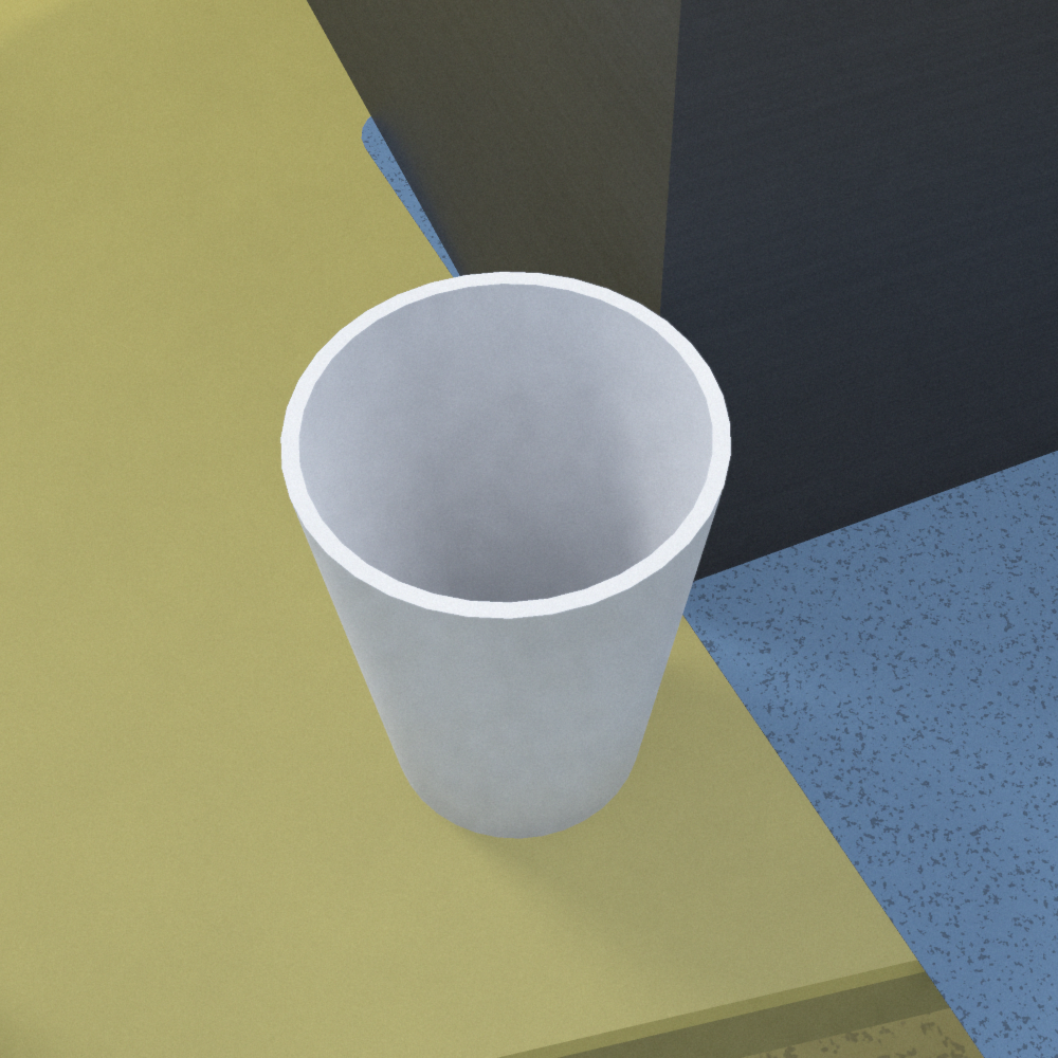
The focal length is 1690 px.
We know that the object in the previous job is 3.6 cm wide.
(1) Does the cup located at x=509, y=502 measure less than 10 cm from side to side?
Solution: yes
